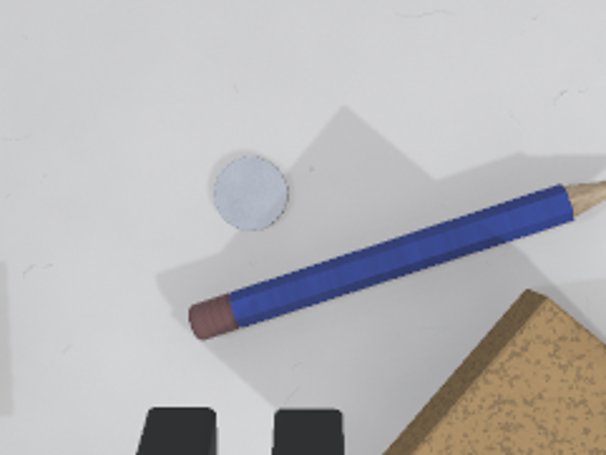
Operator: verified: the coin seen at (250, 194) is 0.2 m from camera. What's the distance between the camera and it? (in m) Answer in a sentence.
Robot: The camera is 0.2 m from the coin seen at (250, 194).
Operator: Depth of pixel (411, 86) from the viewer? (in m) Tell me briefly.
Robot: Depth: 0.197 m.
